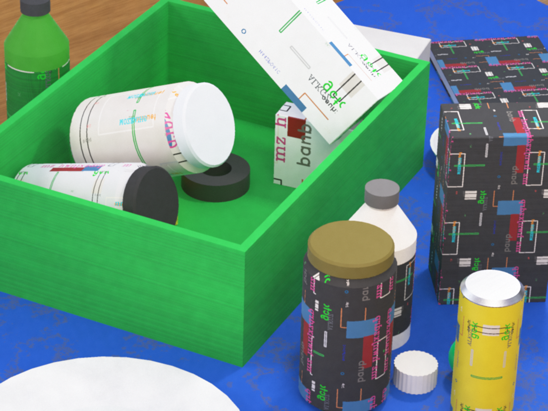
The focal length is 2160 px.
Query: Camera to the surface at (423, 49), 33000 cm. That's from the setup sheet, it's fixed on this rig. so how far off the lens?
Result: 33000 cm can't be right. It looks like about 235 cm.
